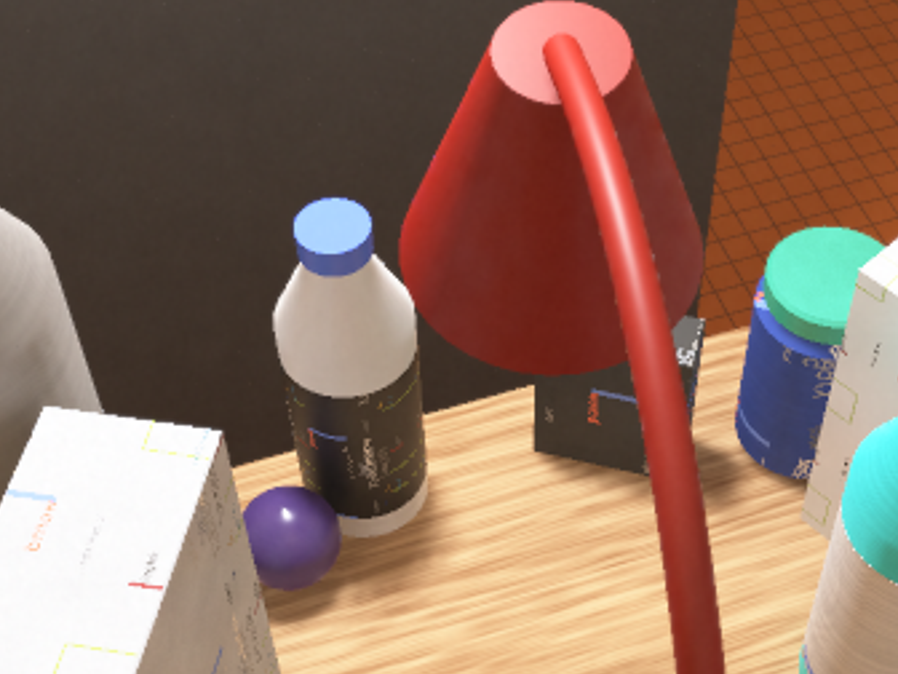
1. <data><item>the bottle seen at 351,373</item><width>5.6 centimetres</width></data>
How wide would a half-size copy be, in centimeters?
2.8 centimetres.
